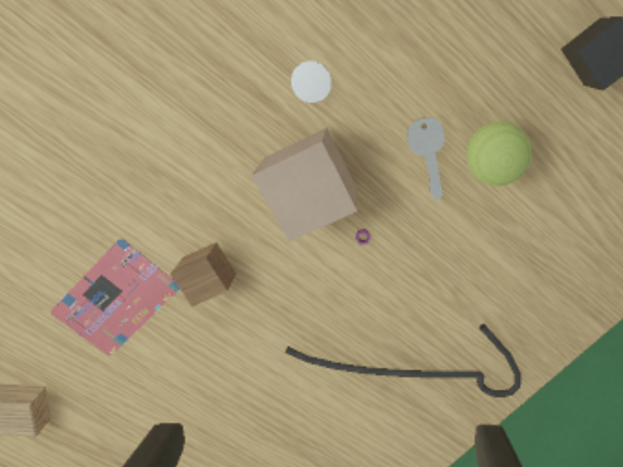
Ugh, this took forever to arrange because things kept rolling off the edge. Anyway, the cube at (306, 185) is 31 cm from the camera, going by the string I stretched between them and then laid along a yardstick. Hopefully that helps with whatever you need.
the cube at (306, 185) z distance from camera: 31 cm
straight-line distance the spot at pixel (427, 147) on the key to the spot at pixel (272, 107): 10 cm
